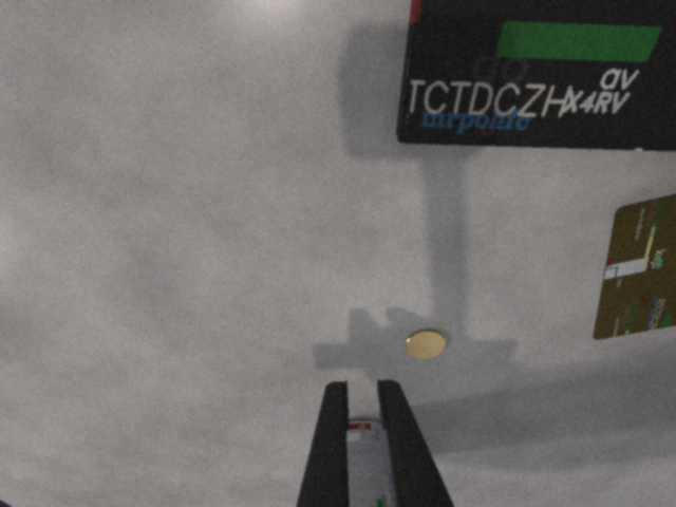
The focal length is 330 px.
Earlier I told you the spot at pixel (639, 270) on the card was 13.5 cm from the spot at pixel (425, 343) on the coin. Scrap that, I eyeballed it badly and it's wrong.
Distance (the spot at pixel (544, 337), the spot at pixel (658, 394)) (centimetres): 10.7
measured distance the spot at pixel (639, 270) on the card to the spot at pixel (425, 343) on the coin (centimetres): 11.1
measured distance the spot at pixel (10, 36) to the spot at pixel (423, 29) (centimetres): 13.7
